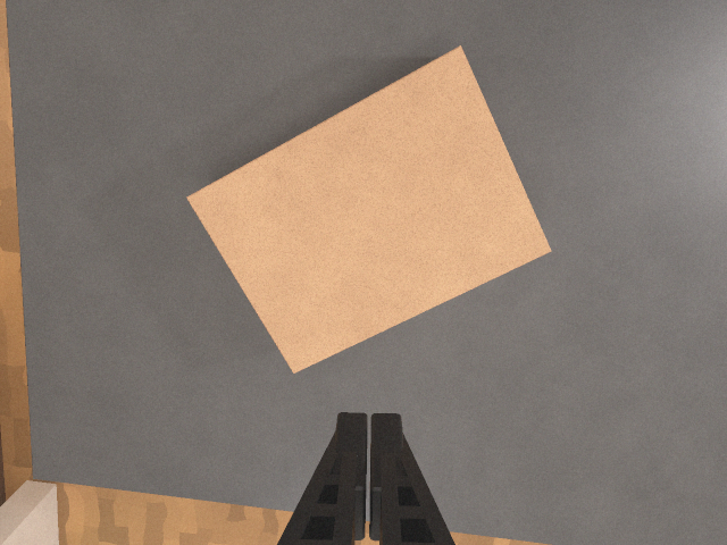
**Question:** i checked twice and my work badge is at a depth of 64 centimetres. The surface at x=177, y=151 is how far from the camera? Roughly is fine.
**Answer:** 39 centimetres

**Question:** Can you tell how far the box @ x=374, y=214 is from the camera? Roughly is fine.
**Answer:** 35 centimetres

